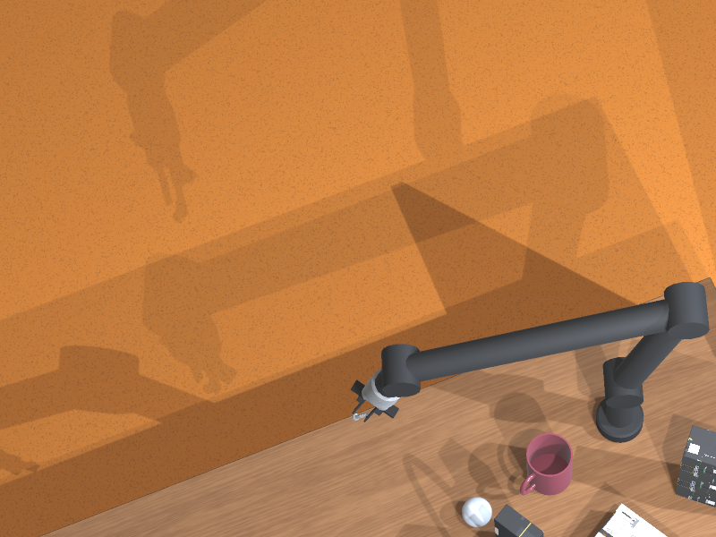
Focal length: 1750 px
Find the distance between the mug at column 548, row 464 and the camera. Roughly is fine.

3.4 m.

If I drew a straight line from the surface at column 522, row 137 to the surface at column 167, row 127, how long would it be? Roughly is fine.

0.9 m.

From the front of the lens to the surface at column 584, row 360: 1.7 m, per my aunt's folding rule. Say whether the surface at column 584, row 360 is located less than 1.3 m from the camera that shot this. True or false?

False.

